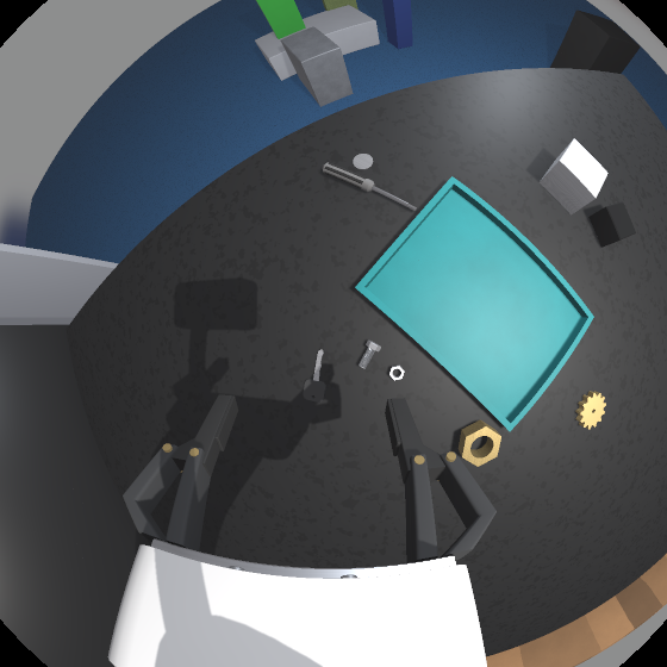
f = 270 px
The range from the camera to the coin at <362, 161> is 10.2 inches.
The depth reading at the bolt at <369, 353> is 10.1 inches.
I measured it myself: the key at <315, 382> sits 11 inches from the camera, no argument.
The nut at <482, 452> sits 9.3 inches from the camera.
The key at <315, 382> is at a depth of 11 inches.
